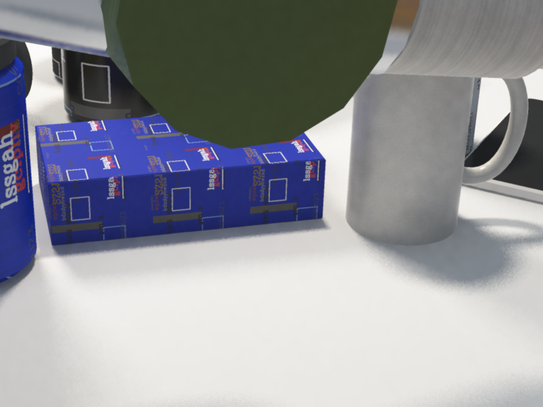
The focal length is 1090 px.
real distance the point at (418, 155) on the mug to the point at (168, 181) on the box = 5.5 inches
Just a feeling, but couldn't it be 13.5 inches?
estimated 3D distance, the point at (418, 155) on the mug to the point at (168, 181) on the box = 5.5 inches
